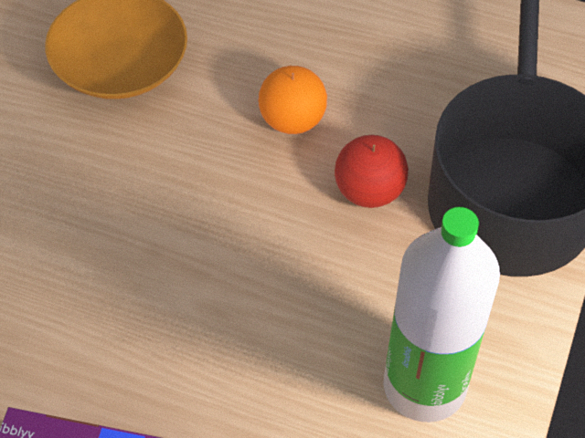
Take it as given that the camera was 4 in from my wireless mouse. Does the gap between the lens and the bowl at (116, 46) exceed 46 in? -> Yes.
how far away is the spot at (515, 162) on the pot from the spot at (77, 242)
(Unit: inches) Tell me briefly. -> approx 20 in
